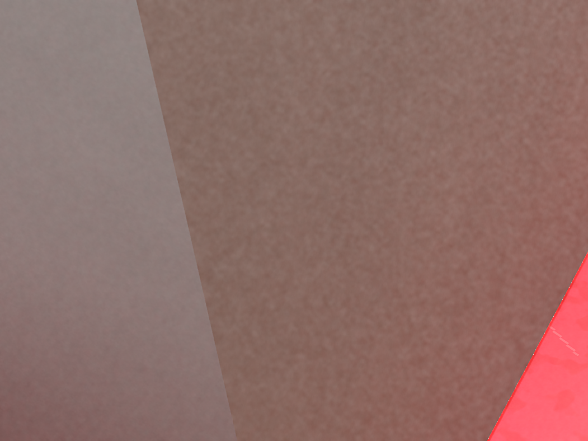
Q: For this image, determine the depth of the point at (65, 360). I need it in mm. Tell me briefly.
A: 379 mm.
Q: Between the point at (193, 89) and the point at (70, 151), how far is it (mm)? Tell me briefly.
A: Somewhere around 23 mm.
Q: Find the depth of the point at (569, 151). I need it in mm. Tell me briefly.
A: Maybe 509 mm.
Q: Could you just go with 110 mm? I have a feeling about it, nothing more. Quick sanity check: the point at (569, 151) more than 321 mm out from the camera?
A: Yes.
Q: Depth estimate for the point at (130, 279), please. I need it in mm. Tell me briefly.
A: Approximately 356 mm.
